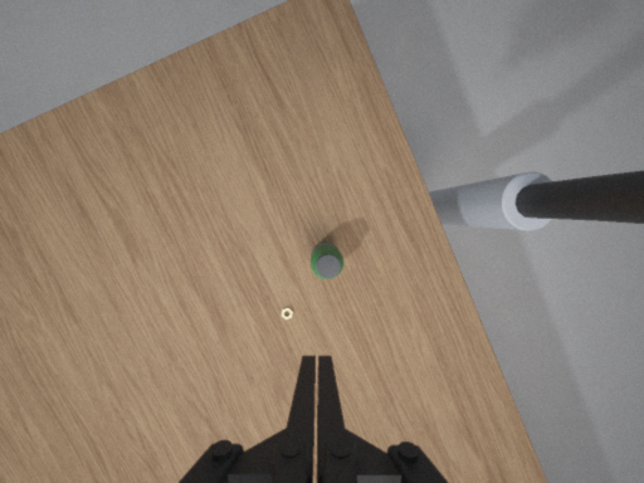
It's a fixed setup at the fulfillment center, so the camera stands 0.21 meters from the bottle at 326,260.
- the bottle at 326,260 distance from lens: 0.21 meters.
